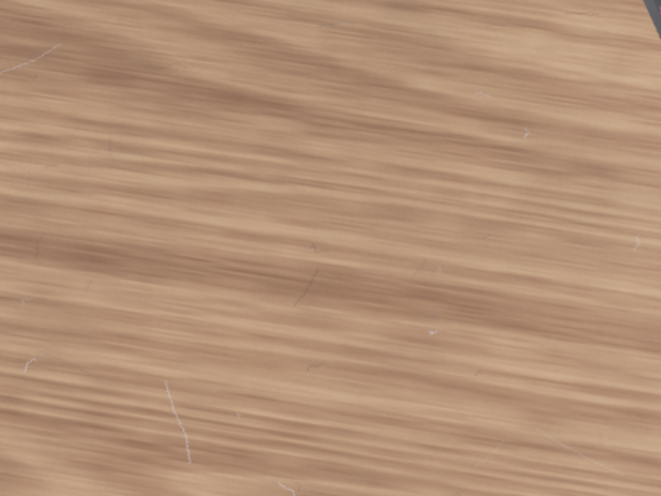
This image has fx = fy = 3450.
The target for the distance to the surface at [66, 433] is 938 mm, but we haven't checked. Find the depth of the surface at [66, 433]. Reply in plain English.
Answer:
Looks like 835 mm.
